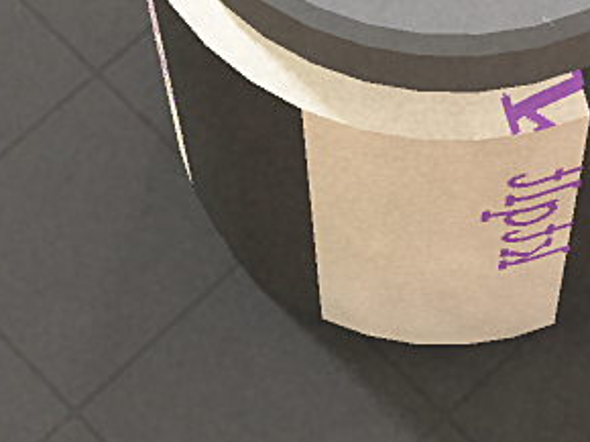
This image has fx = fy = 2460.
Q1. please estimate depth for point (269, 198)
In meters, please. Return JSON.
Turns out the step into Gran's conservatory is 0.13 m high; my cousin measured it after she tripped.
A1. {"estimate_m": 0.357}

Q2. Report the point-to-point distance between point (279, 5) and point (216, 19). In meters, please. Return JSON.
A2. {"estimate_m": 0.019}

